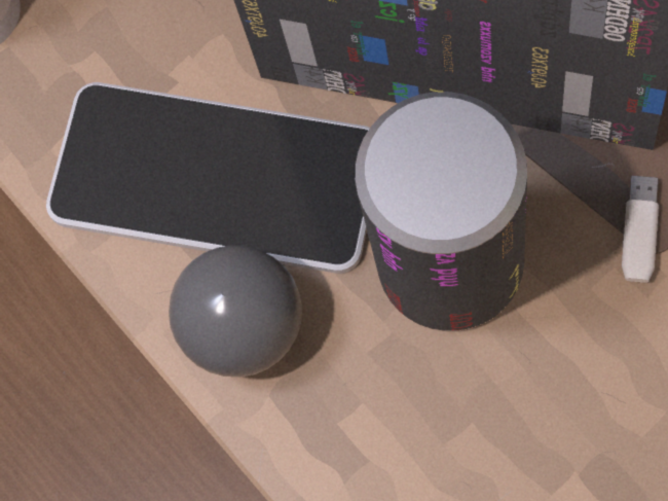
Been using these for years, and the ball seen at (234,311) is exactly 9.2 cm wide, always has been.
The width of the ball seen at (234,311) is 9.2 cm.
